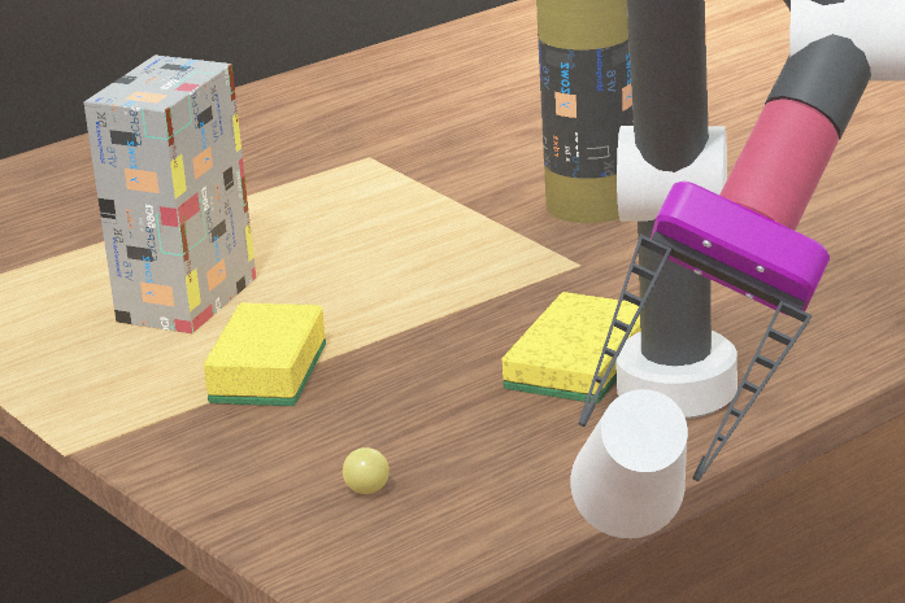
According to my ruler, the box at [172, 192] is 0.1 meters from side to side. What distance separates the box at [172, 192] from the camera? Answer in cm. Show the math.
True size: about 10.0 cm (given)
Opposite edges: (99, 202), (245, 185)
Apparent size = sqrt((245 - 99)^2 + (202 - 185)^2) = 147 px
Focal length: about 2370 px
Distance = focal length * true size / apparent size = 2370 * 10.0 / 147 = 161.2 cm
